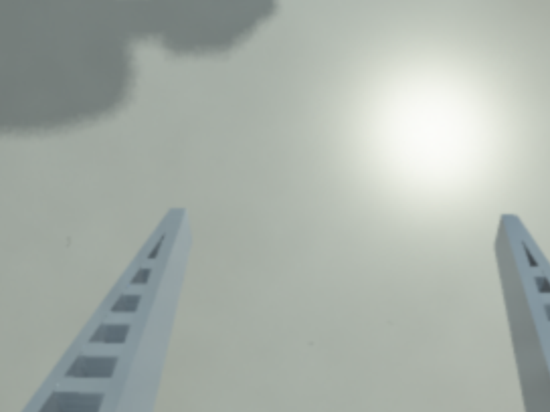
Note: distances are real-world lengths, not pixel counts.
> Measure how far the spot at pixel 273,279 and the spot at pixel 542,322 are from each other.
7 inches
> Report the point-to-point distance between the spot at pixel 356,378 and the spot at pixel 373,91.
5.2 inches
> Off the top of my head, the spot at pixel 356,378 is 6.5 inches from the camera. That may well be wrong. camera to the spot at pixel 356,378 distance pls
11.7 inches
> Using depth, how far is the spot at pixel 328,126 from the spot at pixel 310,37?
1.4 inches
